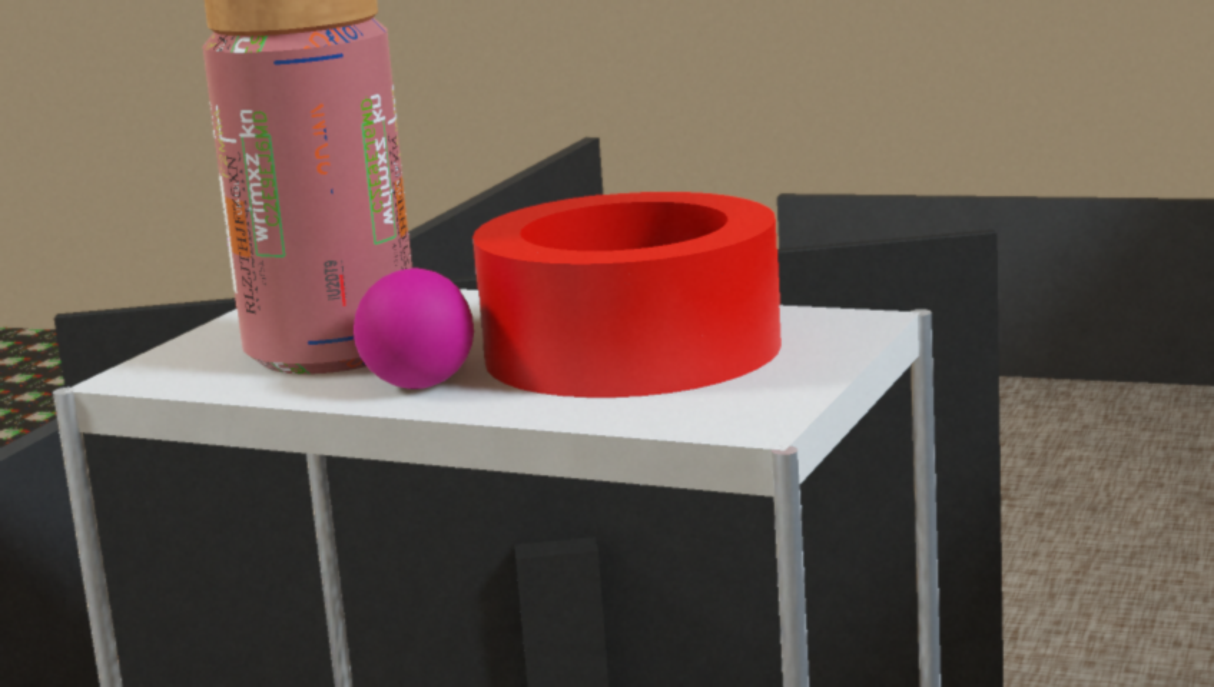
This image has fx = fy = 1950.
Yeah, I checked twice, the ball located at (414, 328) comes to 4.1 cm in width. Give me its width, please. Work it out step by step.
True size = 4.1 cm, as given
Answer: 4.1 cm
